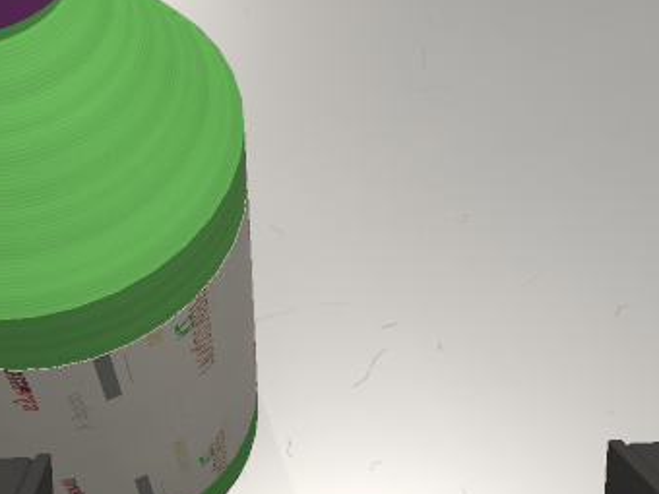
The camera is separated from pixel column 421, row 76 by 310 mm.
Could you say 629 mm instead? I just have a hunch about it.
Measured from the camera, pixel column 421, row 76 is 310 mm away.
